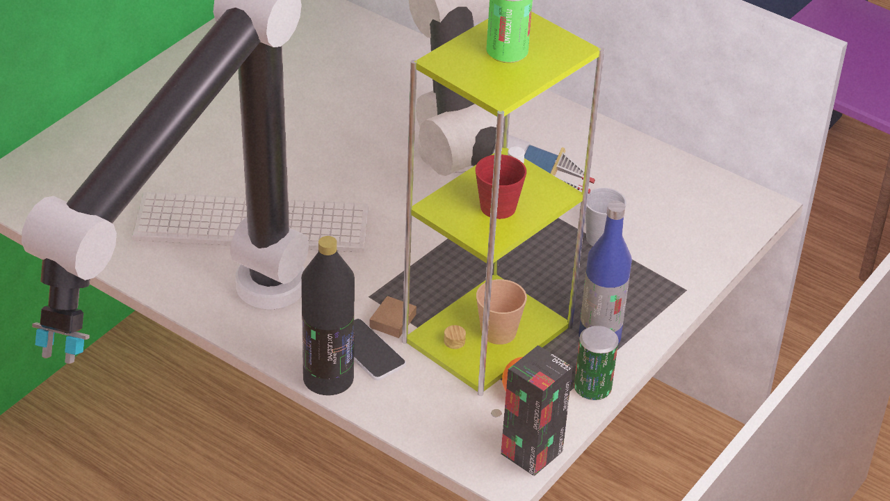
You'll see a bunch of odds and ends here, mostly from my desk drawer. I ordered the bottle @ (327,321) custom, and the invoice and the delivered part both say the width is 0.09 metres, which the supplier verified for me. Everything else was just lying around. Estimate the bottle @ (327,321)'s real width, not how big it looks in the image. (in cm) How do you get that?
Actual span ≈ 9.0 cm (from the question)
So the width is 9.0 cm.
